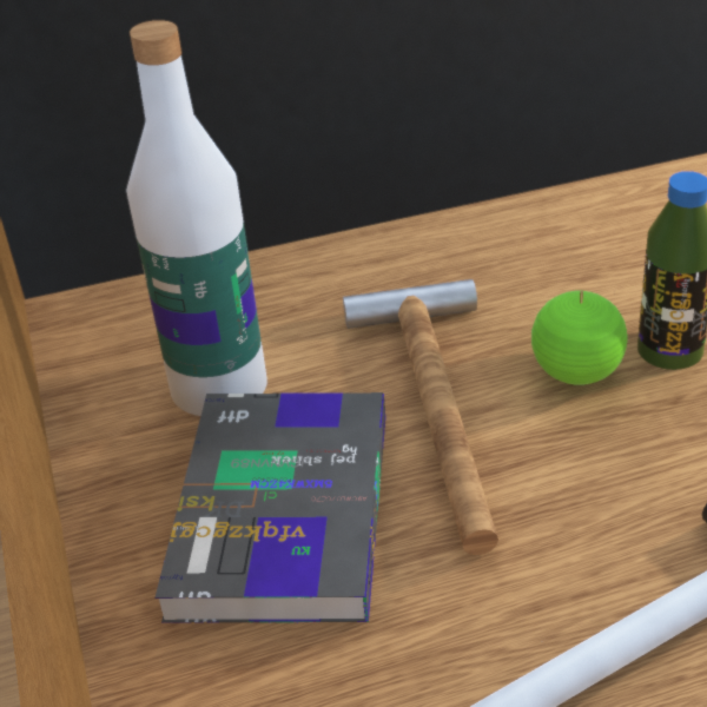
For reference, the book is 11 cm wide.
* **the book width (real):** 11 cm
